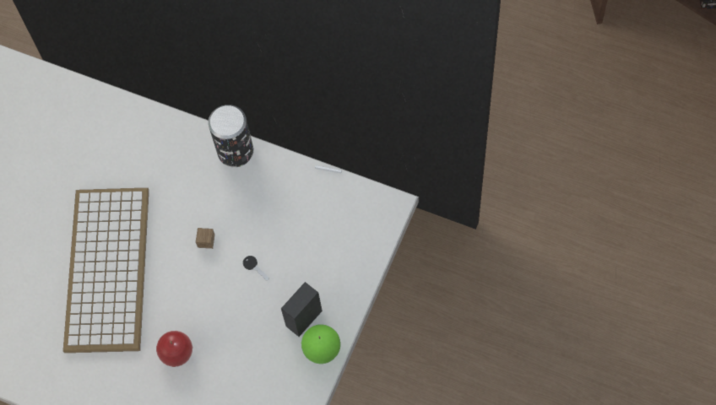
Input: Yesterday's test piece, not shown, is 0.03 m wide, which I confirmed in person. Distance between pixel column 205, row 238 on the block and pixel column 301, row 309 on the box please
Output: Approx. 0.24 m.
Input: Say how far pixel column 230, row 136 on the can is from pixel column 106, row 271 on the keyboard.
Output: Approx. 0.32 m.
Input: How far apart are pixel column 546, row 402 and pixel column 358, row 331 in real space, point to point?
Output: Approx. 1.01 m.
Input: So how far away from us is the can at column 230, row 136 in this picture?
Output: Approx. 2.3 m.
